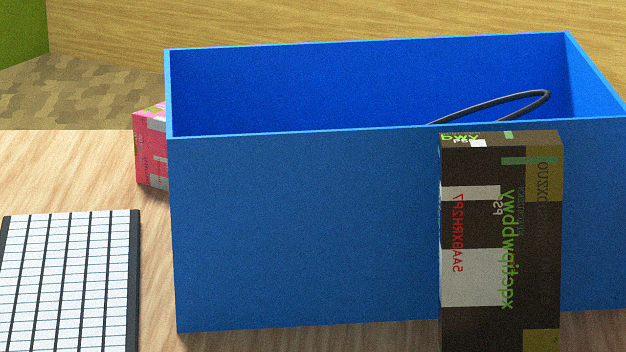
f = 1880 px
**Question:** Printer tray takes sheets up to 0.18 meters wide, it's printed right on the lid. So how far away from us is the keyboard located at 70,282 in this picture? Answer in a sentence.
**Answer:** The depth at the keyboard located at 70,282 is 1.62 meters.

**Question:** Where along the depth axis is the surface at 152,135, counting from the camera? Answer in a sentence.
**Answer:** The camera sees the surface at 152,135 at a depth of 1.86 meters.

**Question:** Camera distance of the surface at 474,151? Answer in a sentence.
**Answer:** The z-distance from the camera to the surface at 474,151 is 1.41 meters.

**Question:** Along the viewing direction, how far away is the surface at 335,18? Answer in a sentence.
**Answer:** The depth of the surface at 335,18 is 4.87 meters.

